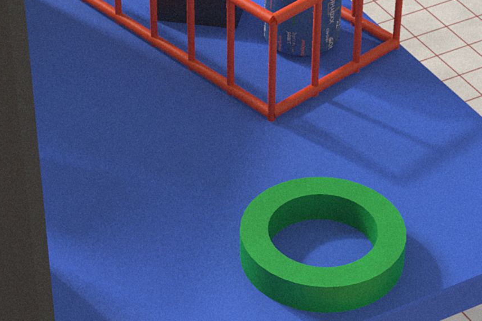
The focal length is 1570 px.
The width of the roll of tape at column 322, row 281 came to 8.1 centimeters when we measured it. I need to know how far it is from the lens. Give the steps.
True size ~ 8.1 cm (given)
Edges: (240, 244), (405, 244)
Size in the image = 405 - 240 = 165 px
Distance from the camera = focal length * true size / size in the image = 1570 * 8.1 / 165 = 77.1 cm
